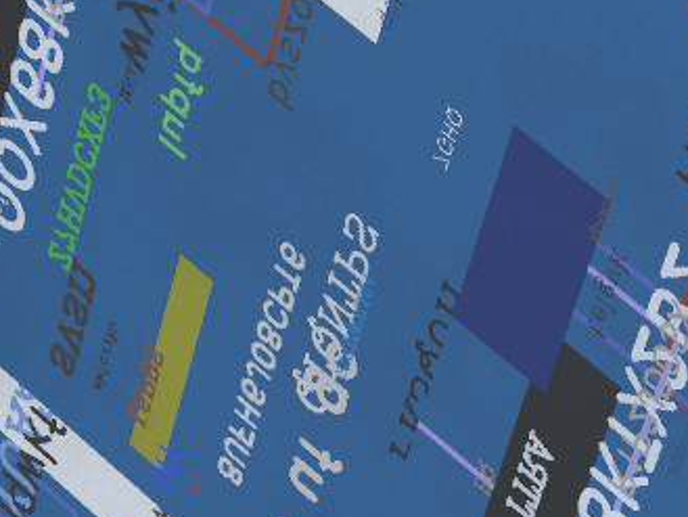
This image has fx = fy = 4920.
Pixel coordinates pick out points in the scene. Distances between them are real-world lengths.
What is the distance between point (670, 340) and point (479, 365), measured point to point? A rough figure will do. 3 cm.
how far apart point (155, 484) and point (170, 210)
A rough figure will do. 4 cm.
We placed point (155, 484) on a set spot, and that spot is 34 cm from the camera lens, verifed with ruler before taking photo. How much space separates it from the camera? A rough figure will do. 34 cm.
